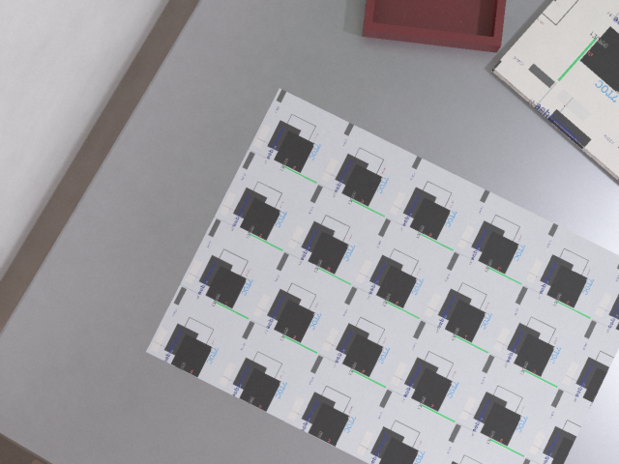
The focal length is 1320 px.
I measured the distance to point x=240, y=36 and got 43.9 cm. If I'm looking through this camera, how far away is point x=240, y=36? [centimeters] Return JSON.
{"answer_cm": 43.9}
